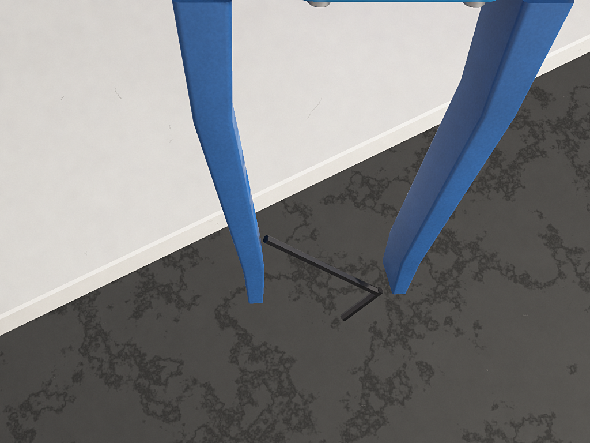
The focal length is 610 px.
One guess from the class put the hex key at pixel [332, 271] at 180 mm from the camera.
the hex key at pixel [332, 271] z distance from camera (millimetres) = 224
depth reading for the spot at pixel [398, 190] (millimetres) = 1361
